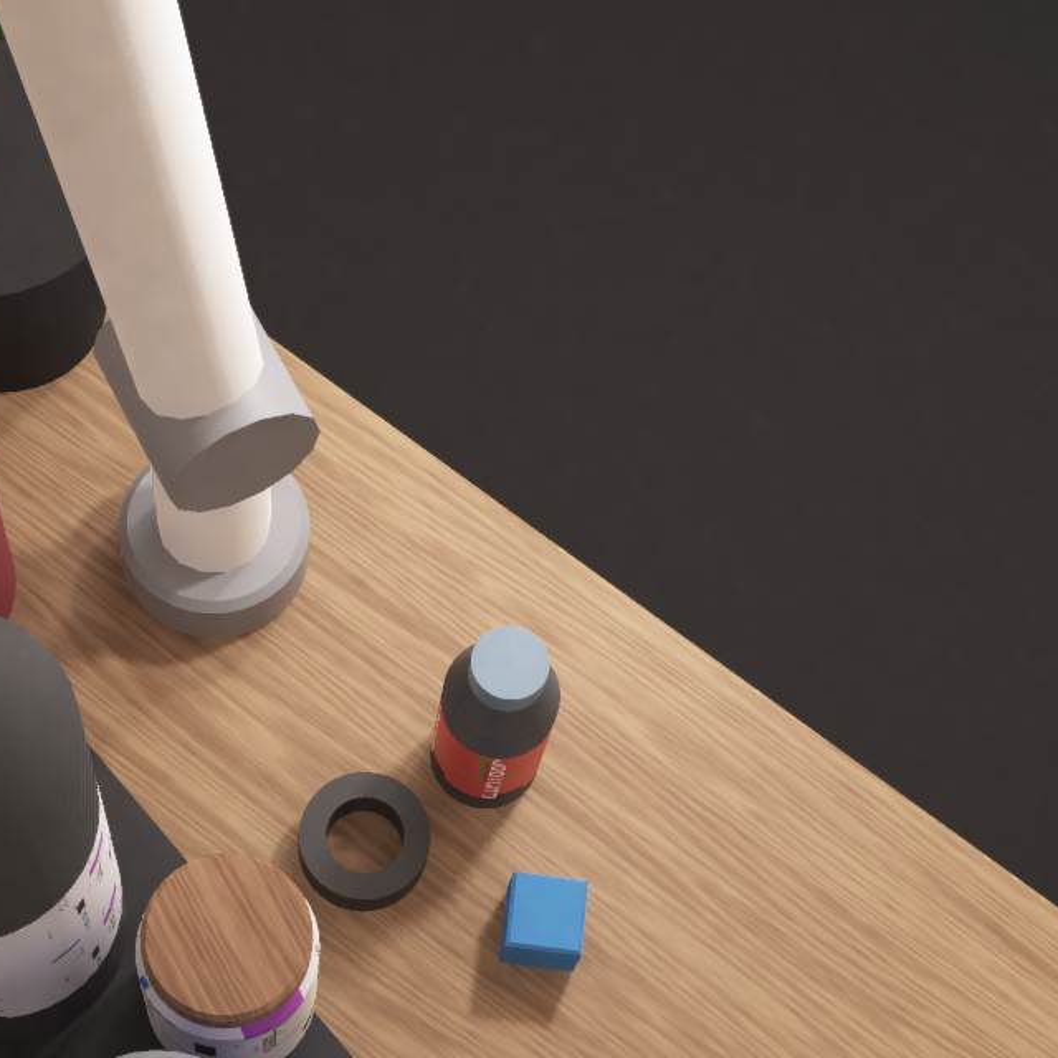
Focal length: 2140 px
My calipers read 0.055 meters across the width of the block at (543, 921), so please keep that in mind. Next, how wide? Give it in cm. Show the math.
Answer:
Real size = 5.5 cm (as stated)
Answer: 5.5 cm
